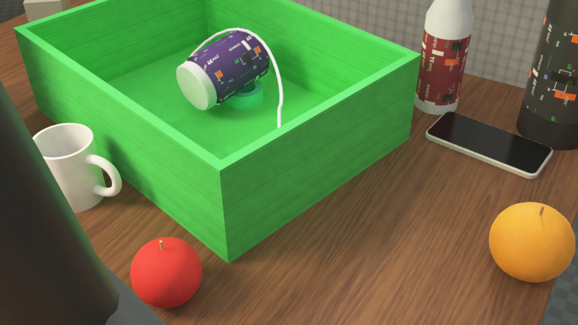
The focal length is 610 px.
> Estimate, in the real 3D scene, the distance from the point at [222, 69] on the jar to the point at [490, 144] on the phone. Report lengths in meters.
0.343 m
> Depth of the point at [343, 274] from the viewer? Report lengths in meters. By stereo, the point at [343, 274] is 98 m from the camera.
Roughly 0.603 m. The 98 m figure must have the wrong number or unit.
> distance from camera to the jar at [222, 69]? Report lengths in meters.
0.766 m
